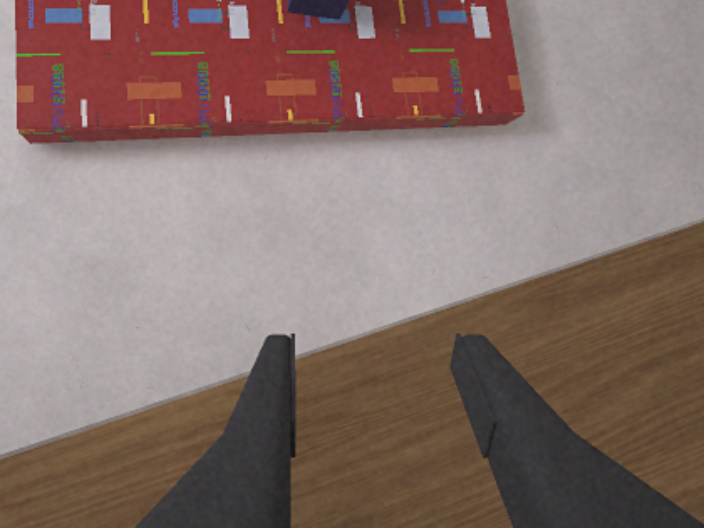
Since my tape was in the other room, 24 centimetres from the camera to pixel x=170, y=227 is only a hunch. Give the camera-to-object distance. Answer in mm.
210 mm
